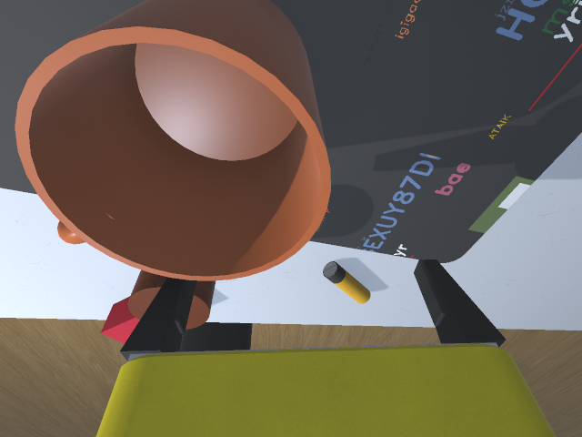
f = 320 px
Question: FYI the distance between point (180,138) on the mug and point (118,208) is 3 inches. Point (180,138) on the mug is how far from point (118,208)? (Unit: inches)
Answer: 3 inches.

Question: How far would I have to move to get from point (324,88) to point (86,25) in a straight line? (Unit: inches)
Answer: 5.1 inches.

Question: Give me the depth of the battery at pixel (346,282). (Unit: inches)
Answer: 11.7 inches.

